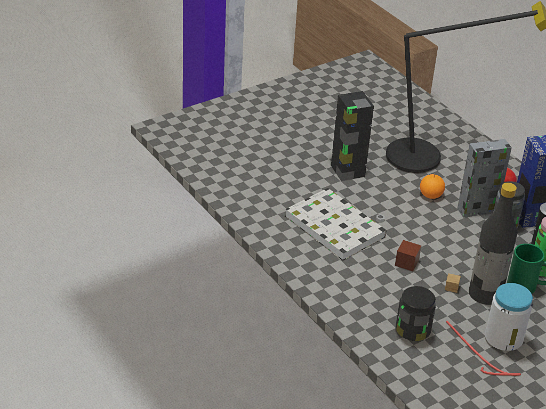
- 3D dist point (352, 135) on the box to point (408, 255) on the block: 0.4 m
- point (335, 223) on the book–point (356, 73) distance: 0.7 m
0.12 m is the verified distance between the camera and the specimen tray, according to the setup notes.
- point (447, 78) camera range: 4.8 m
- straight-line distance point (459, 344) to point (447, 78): 2.6 m
